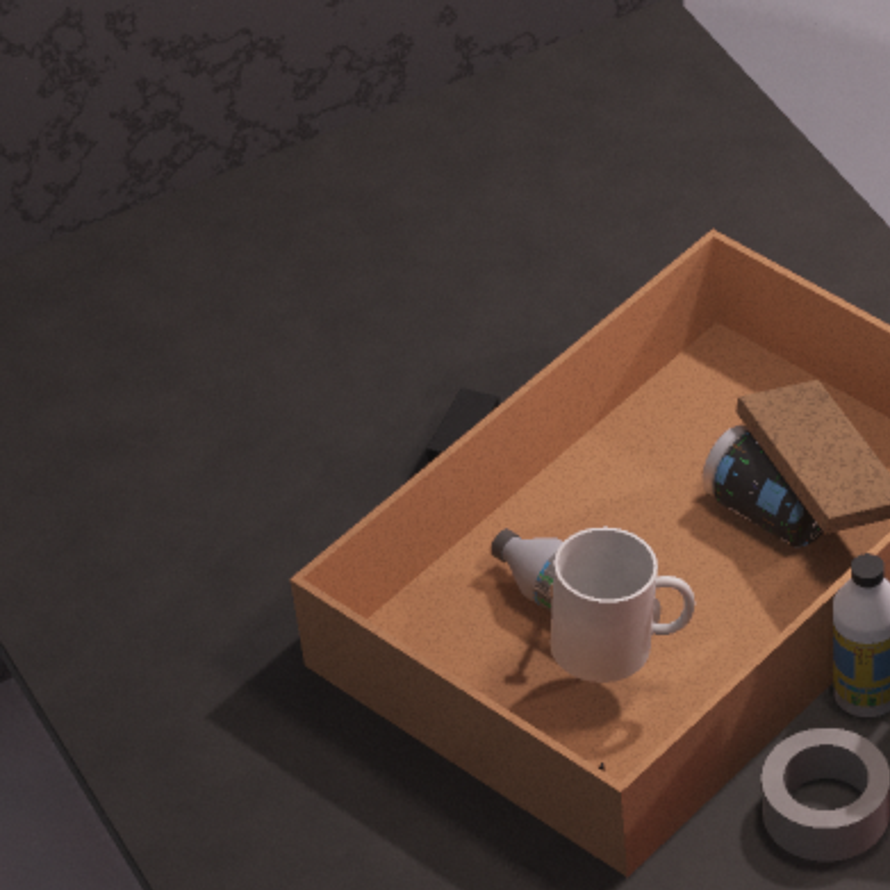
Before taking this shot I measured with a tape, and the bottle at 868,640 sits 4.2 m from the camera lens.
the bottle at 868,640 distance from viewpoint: 4.2 m
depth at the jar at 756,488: 4.43 m
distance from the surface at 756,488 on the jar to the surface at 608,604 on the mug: 0.36 m
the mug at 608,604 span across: 0.17 m
